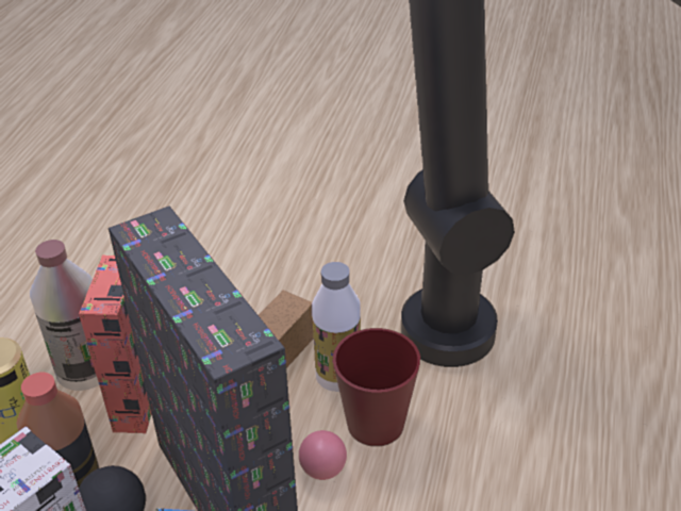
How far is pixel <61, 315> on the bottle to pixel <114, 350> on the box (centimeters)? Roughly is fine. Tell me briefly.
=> About 10 centimetres, straight-line.
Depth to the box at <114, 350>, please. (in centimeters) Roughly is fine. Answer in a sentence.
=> I'd say 90 centimetres.
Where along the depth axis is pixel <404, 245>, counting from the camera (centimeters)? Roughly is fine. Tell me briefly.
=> Somewhere near 122 centimetres.
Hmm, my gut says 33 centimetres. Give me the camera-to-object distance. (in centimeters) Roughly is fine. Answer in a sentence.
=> It's about 122 centimetres away.
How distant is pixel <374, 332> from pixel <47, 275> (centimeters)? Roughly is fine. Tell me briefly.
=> About 35 centimetres apart.
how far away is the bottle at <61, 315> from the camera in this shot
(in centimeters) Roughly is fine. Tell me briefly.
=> Somewhere near 96 centimetres.
